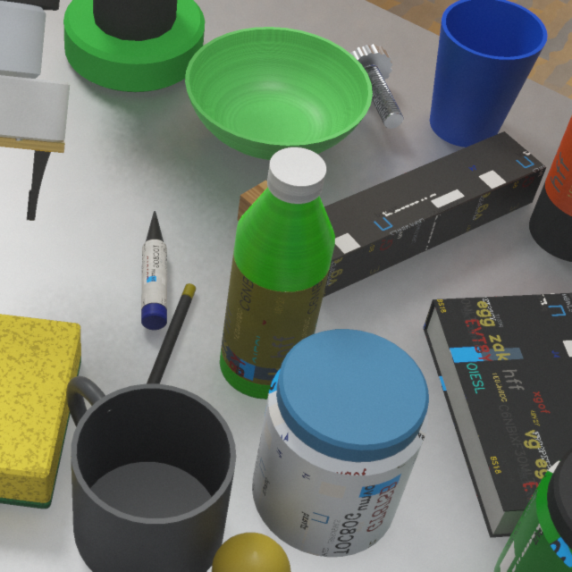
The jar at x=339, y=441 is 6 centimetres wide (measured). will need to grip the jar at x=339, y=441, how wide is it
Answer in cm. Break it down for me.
Real size = 6.0 cm (your figure)
Answer: 6.0 cm
